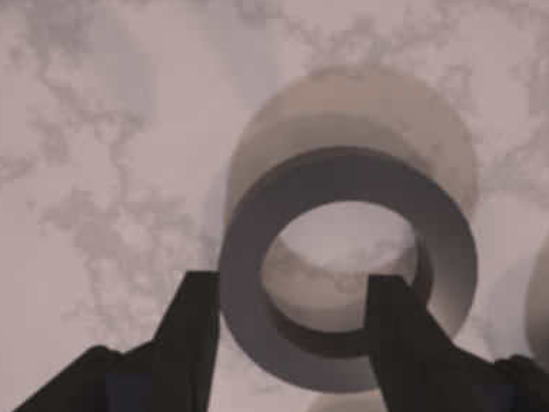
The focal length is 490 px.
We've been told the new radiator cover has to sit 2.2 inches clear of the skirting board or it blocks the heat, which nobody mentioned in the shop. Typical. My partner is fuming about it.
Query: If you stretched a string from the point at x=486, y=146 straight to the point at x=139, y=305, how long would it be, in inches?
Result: Looks like 7.1 inches.
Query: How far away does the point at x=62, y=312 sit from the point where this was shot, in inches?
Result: The depth is 9.6 inches.
